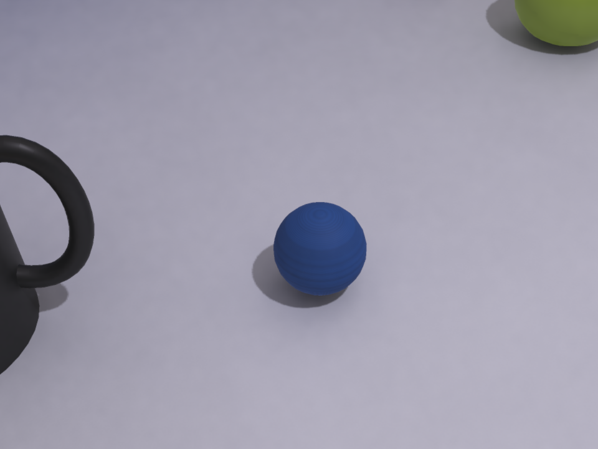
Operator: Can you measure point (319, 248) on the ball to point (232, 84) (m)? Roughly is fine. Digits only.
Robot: 0.21
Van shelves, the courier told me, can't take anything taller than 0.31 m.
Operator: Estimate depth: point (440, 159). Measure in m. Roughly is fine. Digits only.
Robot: 0.39
